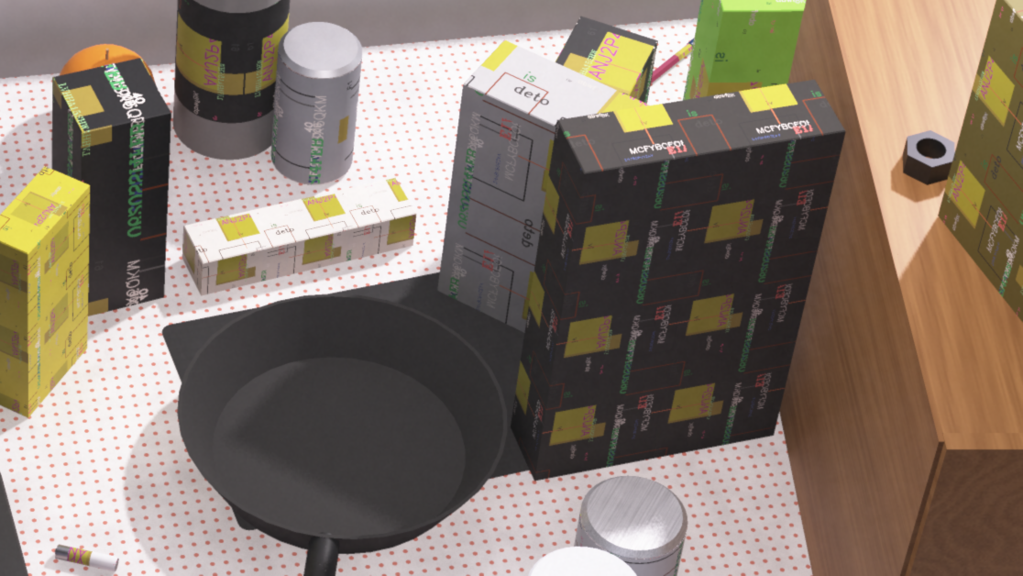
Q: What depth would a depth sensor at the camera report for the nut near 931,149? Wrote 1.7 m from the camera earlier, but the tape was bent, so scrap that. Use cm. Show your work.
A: True size ≈ 3.2 cm
Edges: (904, 151), (951, 163)
Size in pixels = sqrt((951 - 904)^2 + (163 - 151)^2) = 49 px
Focal length ≈ 3170 px
Distance from the camera = focal length * true size / size in pixels = 3170 * 3.2 / 49 = 207.0 cm
